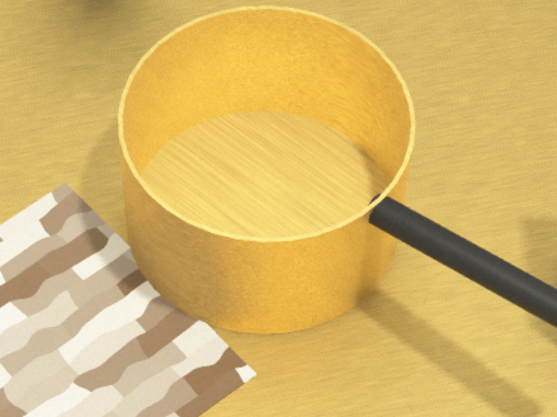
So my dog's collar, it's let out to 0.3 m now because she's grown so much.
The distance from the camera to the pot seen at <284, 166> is 1.9 m.
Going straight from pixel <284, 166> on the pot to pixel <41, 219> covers 0.2 m.
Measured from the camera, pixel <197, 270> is 1.8 m away.
